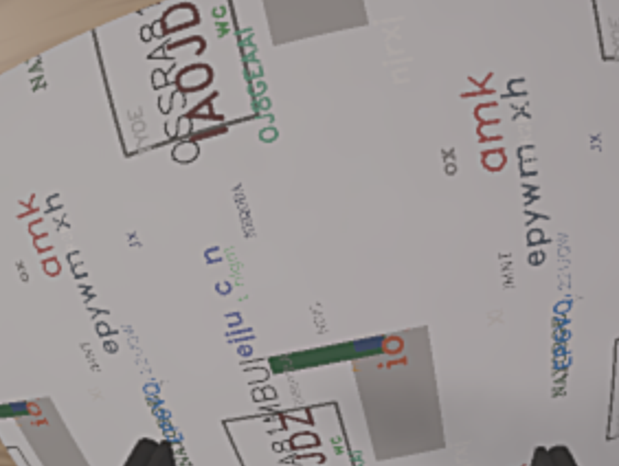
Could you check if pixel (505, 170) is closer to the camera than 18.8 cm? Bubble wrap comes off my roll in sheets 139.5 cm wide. Yes.
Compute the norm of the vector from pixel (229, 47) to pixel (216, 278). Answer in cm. 6 cm.
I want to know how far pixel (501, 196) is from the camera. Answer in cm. 12.1 cm.
